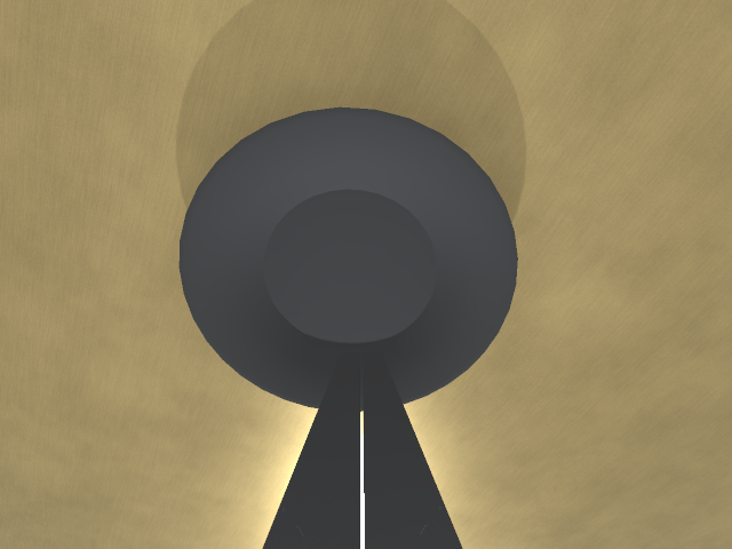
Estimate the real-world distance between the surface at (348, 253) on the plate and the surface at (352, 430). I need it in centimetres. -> 10
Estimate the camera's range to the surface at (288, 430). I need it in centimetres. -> 23
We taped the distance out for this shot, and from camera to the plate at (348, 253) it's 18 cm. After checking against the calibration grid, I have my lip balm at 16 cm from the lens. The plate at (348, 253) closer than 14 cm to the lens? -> nope
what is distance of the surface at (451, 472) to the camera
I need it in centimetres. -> 26
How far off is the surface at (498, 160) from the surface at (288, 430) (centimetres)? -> 20
